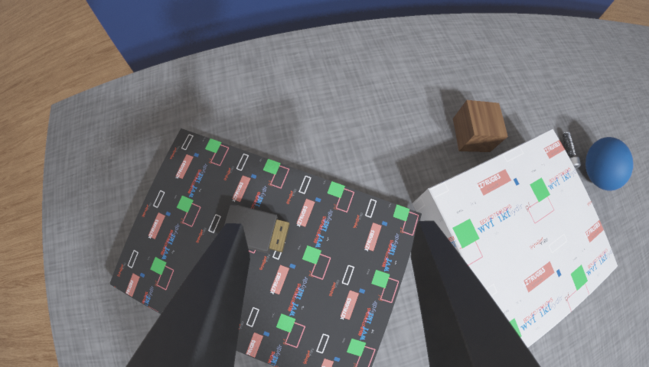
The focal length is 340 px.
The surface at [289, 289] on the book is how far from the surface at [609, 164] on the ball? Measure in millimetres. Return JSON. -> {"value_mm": 318}
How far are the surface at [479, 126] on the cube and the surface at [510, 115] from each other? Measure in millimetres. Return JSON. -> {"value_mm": 80}
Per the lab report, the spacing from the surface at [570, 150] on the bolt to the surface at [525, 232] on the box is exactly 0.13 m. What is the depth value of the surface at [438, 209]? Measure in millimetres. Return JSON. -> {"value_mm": 210}
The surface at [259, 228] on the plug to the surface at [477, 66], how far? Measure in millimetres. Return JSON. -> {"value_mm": 258}
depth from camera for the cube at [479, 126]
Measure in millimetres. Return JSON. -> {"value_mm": 239}
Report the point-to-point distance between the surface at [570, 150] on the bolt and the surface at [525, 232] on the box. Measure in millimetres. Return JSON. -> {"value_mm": 130}
